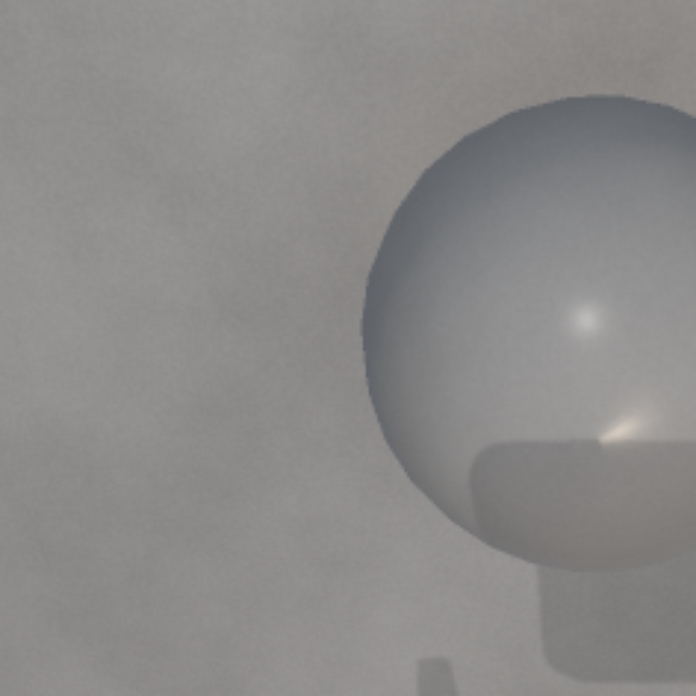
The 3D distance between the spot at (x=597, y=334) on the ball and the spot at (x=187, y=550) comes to 4.9 inches.
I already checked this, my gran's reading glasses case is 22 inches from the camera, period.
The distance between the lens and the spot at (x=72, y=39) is 9.7 inches.
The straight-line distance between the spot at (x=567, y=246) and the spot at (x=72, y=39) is 3.9 inches.
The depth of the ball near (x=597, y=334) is 7.1 inches.
